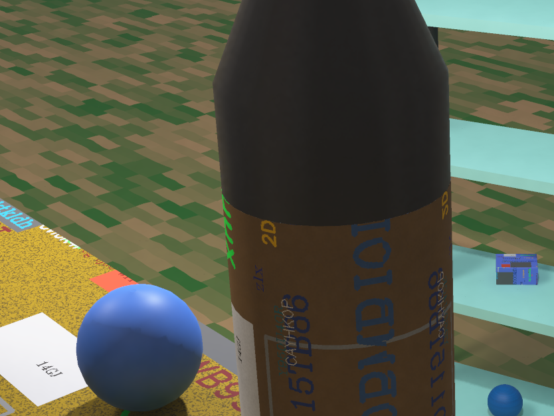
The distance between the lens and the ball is 55.3 centimetres.
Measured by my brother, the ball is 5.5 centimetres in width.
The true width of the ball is 5.5 centimetres.
